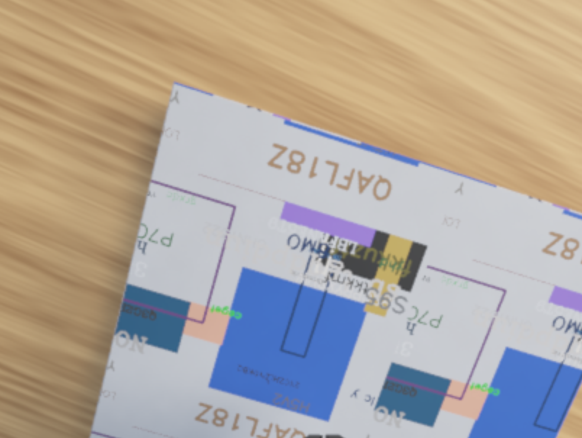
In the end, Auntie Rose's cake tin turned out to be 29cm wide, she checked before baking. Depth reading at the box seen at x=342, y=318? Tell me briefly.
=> The camera is separated from the box seen at x=342, y=318 by 20.2cm.
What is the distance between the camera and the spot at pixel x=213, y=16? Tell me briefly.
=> The distance between the lens and the spot at pixel x=213, y=16 is 22.6cm.
